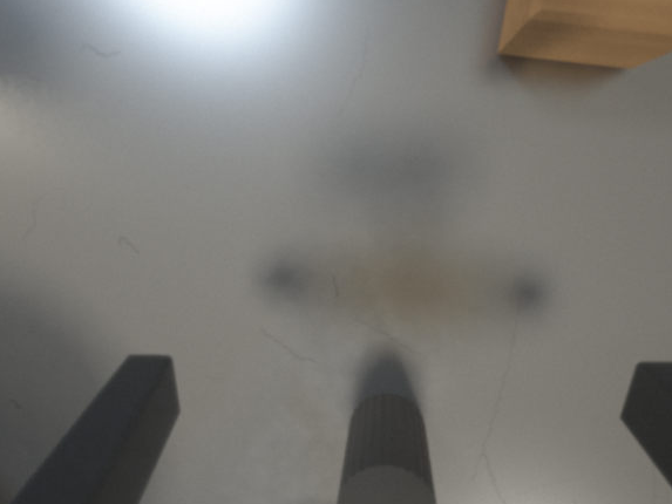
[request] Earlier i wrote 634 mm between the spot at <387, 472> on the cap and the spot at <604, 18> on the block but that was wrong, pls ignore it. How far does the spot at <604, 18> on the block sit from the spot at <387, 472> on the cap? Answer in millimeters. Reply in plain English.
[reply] About 81 mm, straight-line.
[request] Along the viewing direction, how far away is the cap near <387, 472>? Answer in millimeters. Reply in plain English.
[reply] The cap near <387, 472> sits about 85 mm away.
